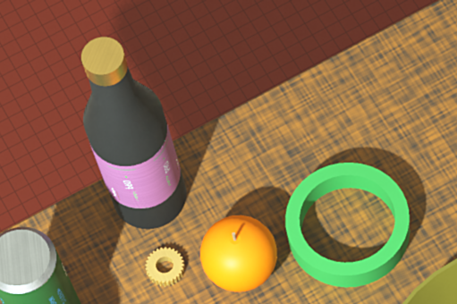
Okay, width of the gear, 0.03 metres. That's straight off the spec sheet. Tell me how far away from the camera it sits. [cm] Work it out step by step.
Physical span = 3.0 cm (your figure)
Opposite edges: (147, 271), (183, 262)
Span in the image = sqrt((183 - 147)^2 + (271 - 262)^2) = 37 px
Focal length: about 2020 px
Distance = focal length * physical span / span in the image = 2020 * 3.0 / 37 = 163.8 cm
